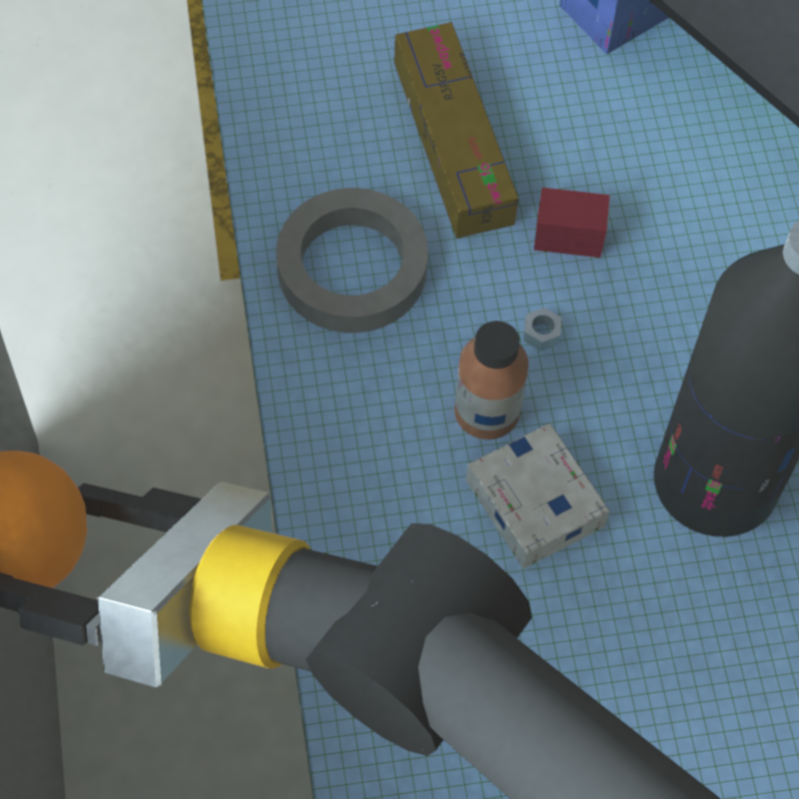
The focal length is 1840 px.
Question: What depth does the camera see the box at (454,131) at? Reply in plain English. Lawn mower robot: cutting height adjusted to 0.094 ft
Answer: I'd estimate 4.5 ft.

